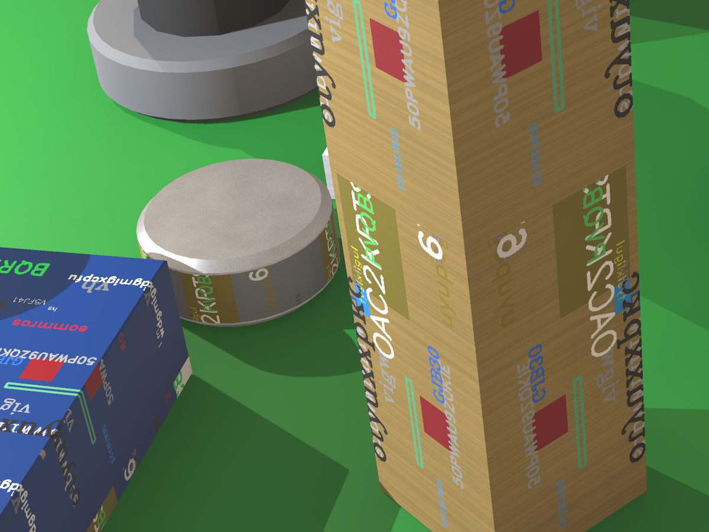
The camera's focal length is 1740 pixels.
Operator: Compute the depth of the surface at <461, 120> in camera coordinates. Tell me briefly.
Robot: Looks like 19.3 inches.
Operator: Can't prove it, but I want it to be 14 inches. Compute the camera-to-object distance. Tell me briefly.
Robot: Maybe 19.3 inches.
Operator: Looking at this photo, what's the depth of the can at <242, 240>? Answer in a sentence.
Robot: I'd estimate 28.6 inches.
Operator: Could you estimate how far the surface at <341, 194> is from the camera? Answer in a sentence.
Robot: It's about 22.2 inches away.
